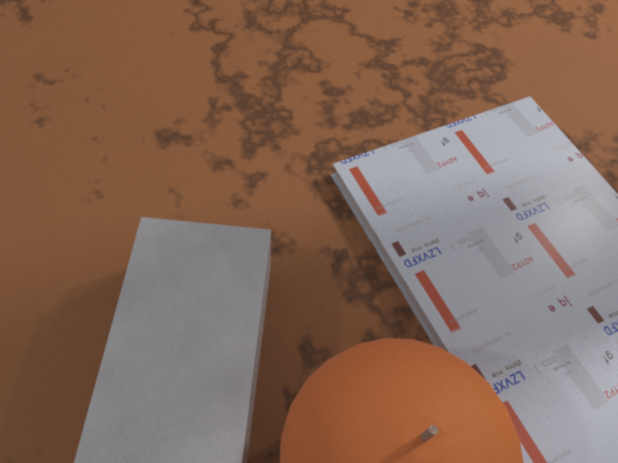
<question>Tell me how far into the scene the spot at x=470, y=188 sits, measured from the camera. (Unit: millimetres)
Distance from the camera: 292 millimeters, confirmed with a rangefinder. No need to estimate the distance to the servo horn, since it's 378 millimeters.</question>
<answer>292</answer>
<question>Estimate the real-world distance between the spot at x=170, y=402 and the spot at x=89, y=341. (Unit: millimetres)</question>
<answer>69</answer>
